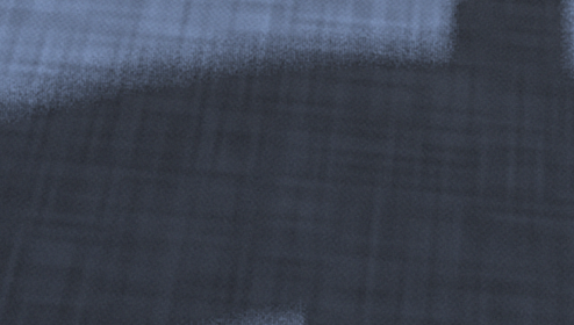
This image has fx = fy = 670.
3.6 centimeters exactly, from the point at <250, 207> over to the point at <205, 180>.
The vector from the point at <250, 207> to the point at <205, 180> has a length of 3.6 centimeters.
